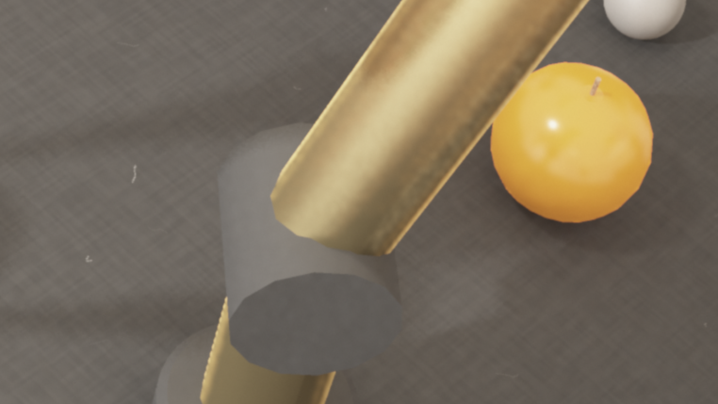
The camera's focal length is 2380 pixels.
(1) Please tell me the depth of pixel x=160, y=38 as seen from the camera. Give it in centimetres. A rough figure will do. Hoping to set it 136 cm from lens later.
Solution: 114 cm
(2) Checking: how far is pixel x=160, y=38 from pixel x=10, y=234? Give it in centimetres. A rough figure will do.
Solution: 14 cm
